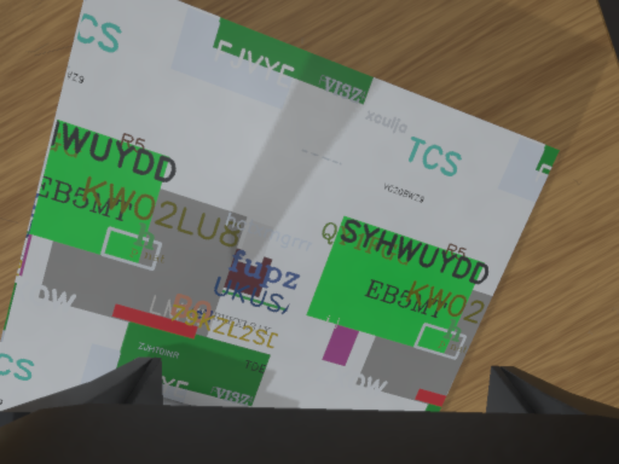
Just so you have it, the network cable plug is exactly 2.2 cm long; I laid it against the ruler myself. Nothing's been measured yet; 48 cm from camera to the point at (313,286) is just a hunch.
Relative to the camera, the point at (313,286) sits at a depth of 16 cm.
